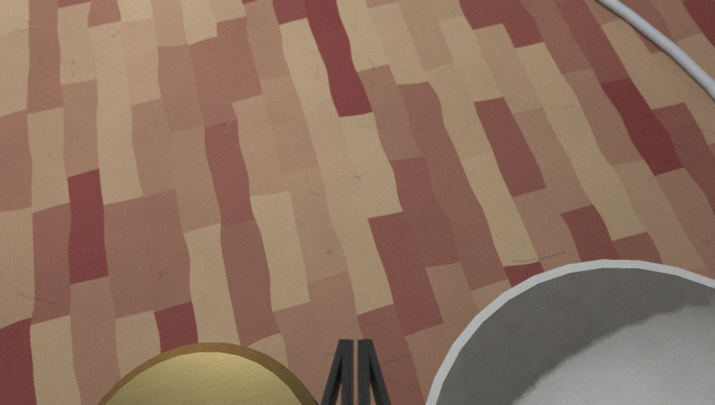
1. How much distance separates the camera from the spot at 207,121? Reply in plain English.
It's about 26.7cm away.
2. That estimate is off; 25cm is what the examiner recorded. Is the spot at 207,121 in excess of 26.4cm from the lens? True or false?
false
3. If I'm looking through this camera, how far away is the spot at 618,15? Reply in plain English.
Depth: 27.2cm.
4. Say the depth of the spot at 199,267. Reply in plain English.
The depth is 22cm.
